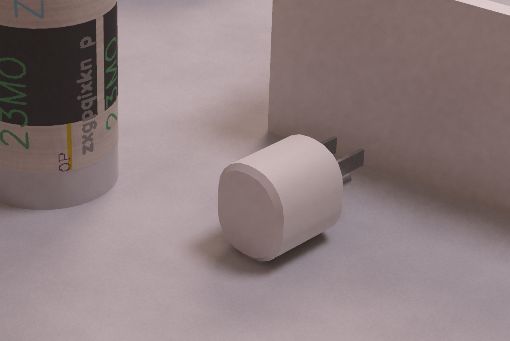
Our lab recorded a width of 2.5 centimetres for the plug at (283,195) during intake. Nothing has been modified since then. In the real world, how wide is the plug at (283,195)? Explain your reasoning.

Actual size: about 2.5 cm (given)
There's nothing to calculate: the width is 2.5 cm.
